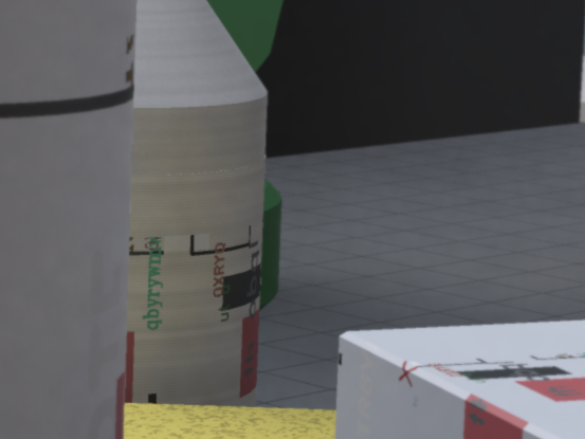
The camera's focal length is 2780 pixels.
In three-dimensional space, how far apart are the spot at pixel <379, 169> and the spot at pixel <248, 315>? 525 millimetres
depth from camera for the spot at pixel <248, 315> 549 millimetres
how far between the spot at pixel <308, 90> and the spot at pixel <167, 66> 876 millimetres
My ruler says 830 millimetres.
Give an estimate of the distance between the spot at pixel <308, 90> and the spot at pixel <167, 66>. 830 millimetres
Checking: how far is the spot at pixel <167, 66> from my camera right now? 501 millimetres
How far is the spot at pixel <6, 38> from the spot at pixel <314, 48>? 1052 millimetres
